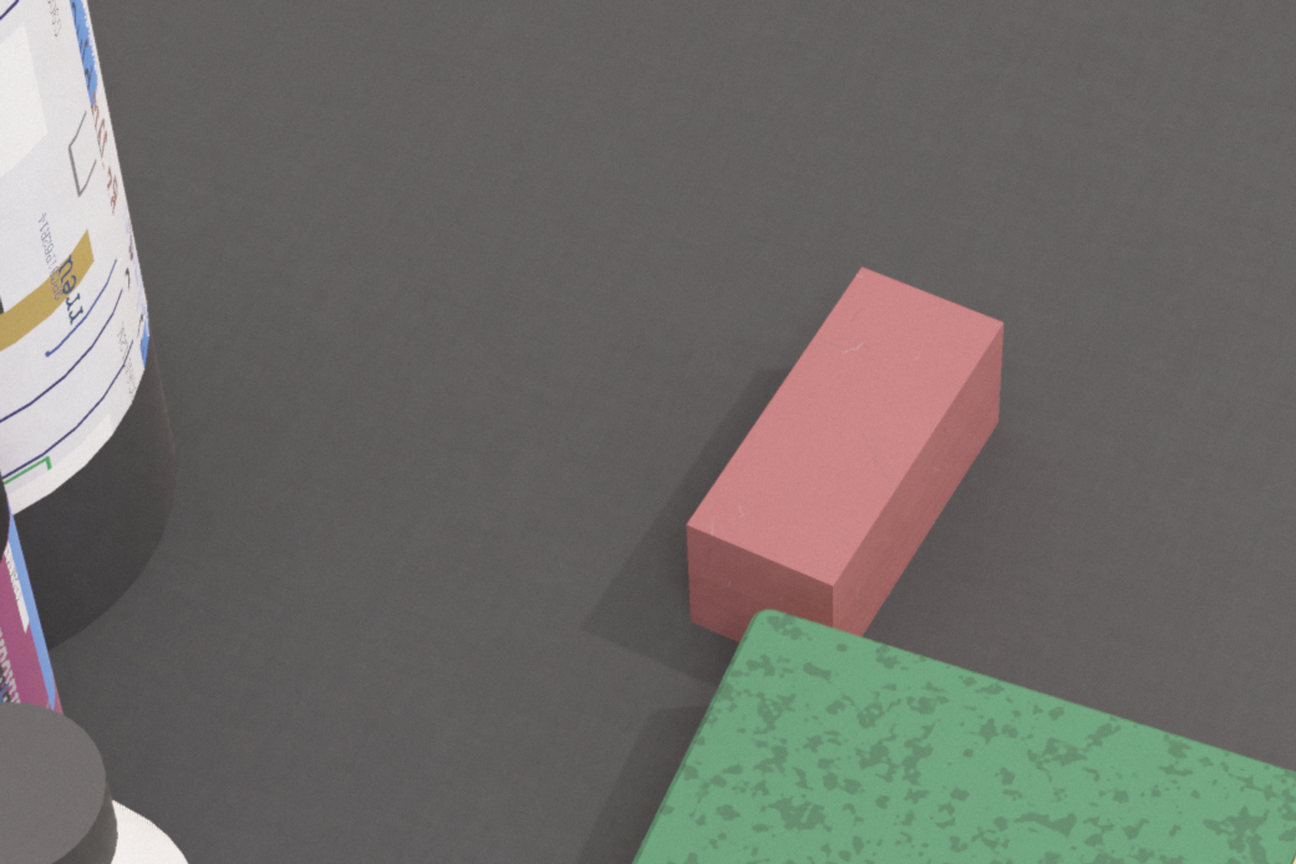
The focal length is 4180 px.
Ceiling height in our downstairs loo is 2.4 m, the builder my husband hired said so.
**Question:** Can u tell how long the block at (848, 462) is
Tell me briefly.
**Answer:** I'd say 0.072 m.

